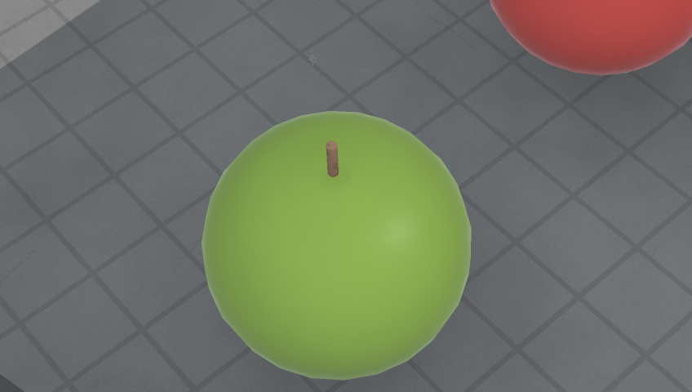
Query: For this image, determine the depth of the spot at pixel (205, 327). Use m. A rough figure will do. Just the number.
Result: 0.31
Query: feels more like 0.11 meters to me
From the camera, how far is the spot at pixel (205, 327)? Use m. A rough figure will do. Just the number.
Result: 0.31
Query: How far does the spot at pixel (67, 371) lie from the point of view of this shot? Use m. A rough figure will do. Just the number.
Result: 0.31
